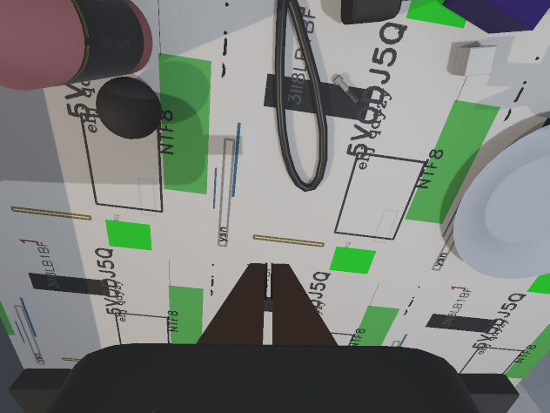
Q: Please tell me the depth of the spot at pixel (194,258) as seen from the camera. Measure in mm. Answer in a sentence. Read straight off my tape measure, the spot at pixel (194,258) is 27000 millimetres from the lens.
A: That 27000 millimetres doesn't fit this picture. I'd estimate 279 millimetres.
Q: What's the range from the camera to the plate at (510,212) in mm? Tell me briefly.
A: 252 millimetres, roughly.
